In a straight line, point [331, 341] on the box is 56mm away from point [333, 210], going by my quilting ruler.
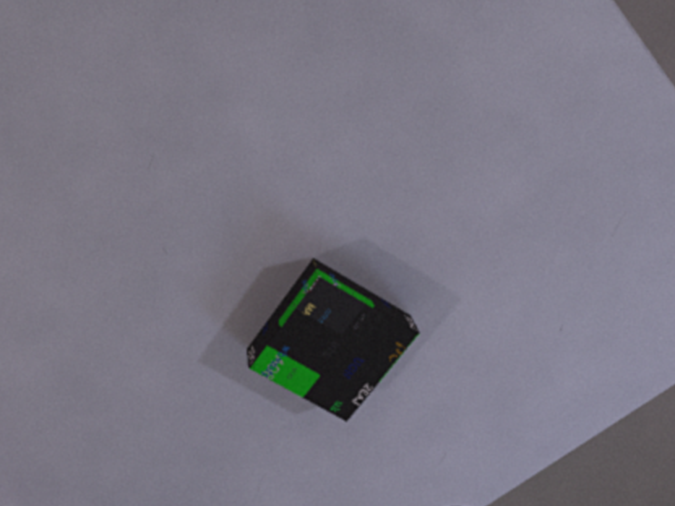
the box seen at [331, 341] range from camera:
308mm
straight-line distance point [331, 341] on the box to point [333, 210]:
56mm
